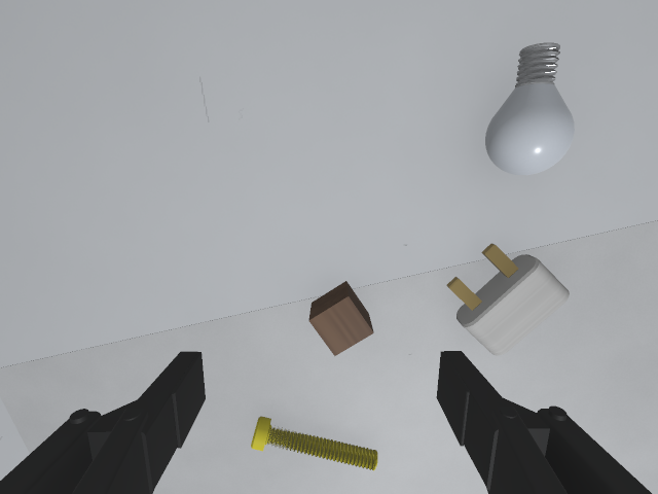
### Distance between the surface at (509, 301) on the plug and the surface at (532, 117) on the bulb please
7.6 cm

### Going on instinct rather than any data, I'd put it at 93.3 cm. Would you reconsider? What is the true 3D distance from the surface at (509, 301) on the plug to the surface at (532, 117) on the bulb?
7.6 cm

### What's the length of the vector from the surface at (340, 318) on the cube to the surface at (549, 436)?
8.2 cm

